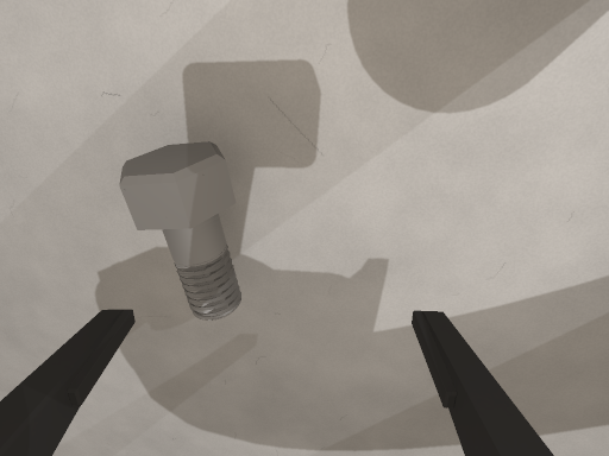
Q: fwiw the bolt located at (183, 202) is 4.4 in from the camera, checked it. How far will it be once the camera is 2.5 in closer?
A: 1.9 in
